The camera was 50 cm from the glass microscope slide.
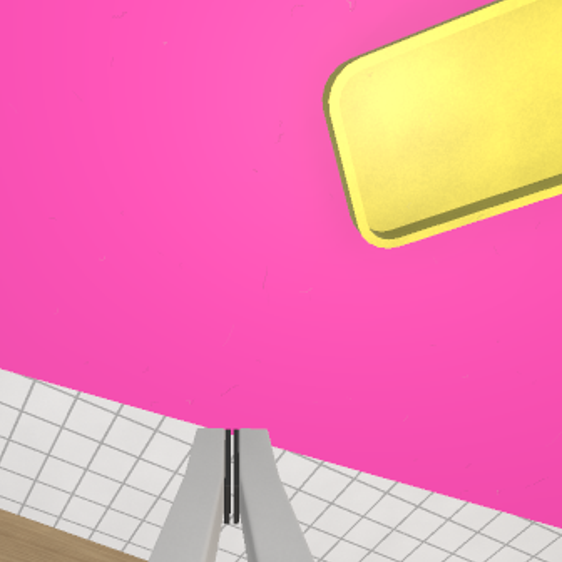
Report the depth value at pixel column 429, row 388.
Looks like 21.9 cm.
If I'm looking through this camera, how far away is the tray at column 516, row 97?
Depth: 17 cm.
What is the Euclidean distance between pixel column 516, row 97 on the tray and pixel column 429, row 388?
About 11.8 cm.
